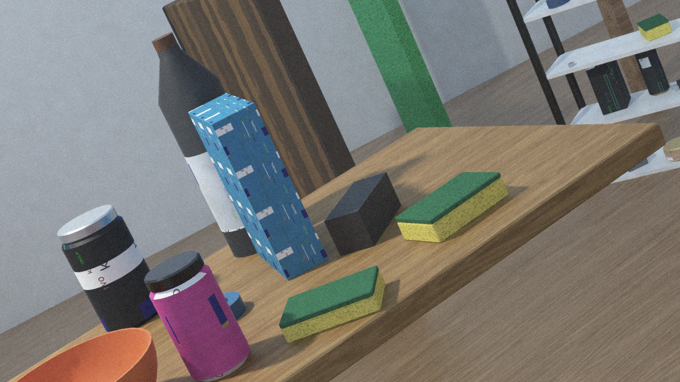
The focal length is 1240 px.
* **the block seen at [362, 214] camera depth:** 1.49 m
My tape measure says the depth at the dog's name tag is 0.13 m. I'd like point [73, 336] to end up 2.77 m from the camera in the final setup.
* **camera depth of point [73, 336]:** 3.95 m
